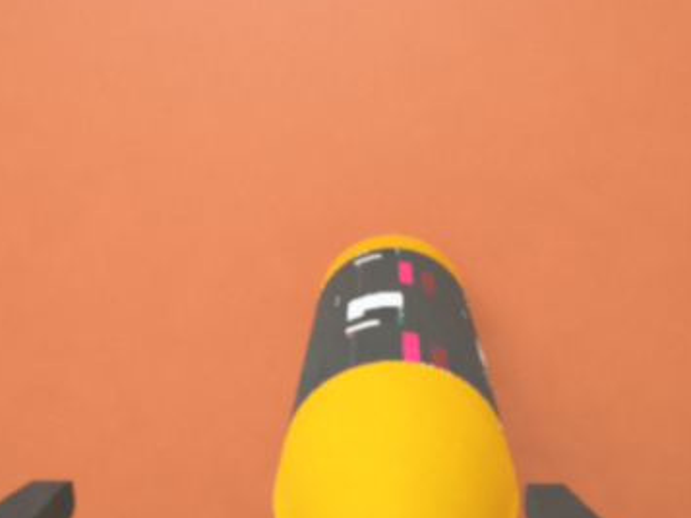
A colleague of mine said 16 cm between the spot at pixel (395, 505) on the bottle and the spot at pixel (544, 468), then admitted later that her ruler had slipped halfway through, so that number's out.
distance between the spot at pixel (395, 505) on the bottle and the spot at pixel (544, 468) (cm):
17.8
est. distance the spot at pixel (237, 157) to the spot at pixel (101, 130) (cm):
4.6
